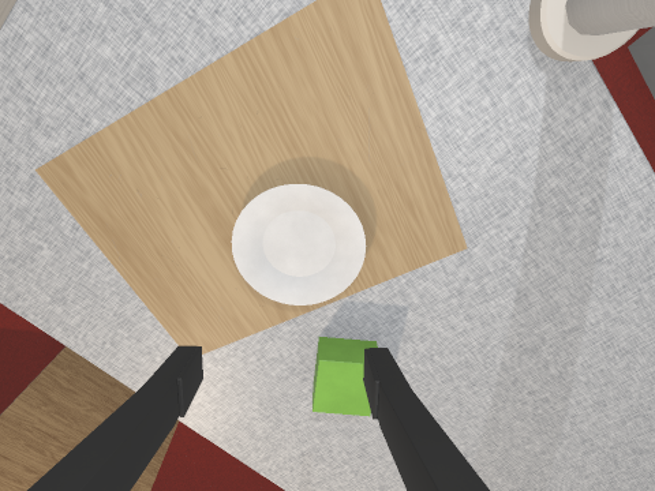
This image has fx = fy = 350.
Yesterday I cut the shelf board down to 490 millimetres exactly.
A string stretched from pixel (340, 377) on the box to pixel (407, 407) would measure 334 millimetres.
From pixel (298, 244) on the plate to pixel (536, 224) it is 259 millimetres.
